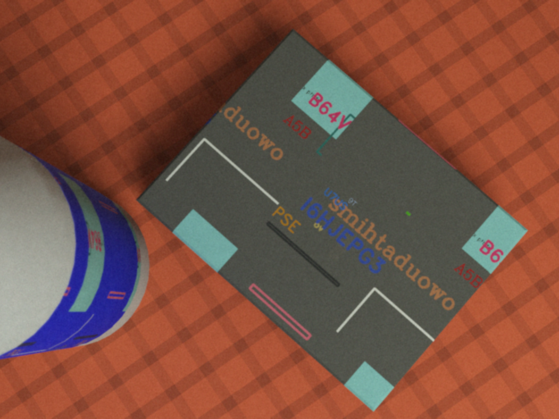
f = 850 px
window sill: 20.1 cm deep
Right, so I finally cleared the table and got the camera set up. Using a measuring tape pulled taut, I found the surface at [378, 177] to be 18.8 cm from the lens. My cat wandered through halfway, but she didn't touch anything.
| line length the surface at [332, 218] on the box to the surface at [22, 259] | 8 cm |
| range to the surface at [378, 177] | 18.8 cm |
